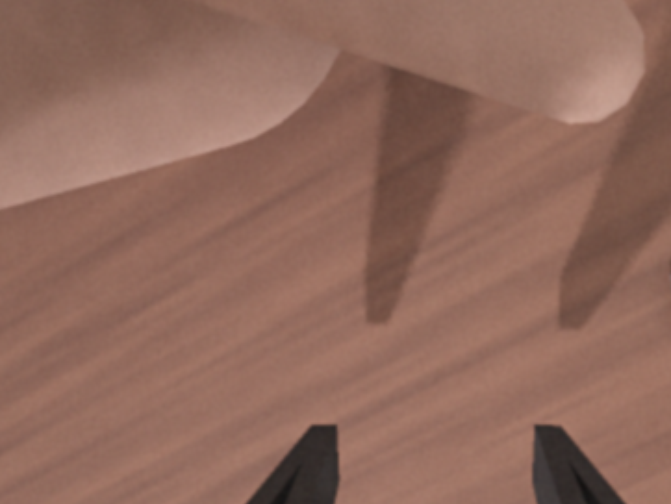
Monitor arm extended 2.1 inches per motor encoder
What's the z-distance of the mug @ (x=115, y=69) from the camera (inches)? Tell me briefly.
Maybe 1.8 inches.
